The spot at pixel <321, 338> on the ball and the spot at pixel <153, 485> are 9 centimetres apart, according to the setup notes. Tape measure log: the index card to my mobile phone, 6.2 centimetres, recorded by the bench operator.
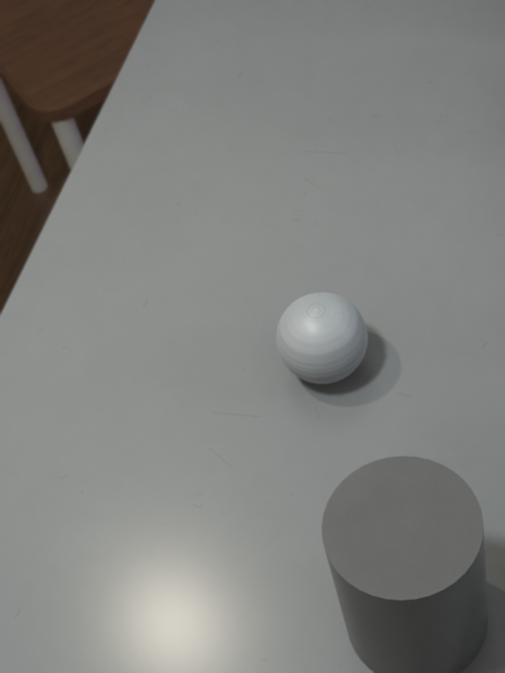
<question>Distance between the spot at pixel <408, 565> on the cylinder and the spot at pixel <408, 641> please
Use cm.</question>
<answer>3.3 centimetres.</answer>
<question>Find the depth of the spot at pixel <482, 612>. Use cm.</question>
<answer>40.6 centimetres.</answer>
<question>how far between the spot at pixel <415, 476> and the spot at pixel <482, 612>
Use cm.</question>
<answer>5.6 centimetres.</answer>
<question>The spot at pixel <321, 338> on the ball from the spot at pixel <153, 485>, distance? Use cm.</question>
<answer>9 centimetres.</answer>
